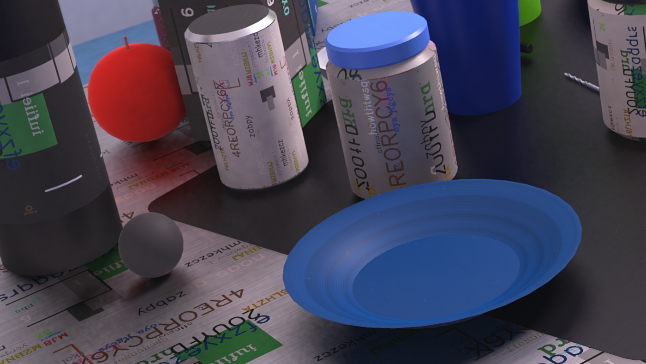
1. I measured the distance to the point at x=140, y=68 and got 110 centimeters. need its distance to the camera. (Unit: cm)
110
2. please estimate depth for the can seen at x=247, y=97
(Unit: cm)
98.5
